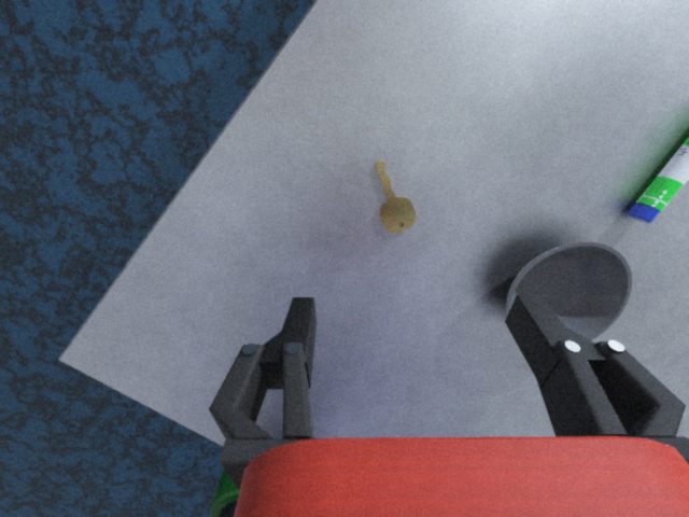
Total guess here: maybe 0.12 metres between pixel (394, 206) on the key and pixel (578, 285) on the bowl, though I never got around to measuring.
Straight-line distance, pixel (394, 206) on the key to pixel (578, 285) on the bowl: 0.18 metres.
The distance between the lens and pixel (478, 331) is 0.28 metres.
